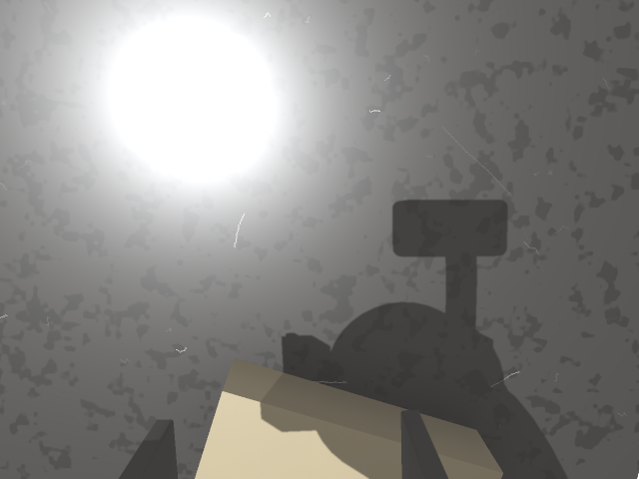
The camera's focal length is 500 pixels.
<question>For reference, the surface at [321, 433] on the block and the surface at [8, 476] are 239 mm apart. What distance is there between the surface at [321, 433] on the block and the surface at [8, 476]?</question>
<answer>It's 239 mm, as stated.</answer>
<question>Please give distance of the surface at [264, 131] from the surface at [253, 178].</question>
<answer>Straight line: 32 mm.</answer>
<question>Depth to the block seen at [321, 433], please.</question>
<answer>305 mm.</answer>
